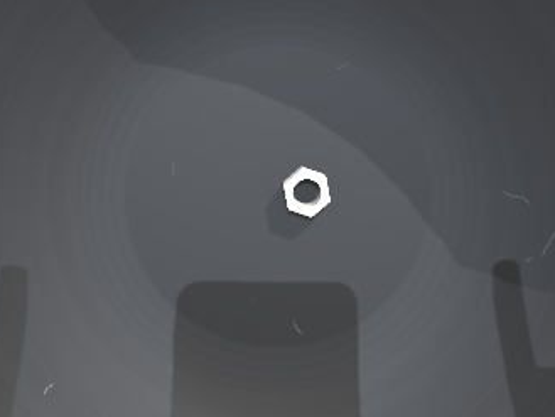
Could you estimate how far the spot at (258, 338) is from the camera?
169 millimeters
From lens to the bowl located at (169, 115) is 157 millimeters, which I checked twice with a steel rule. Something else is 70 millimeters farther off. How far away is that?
227 millimeters
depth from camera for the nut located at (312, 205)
158 millimeters
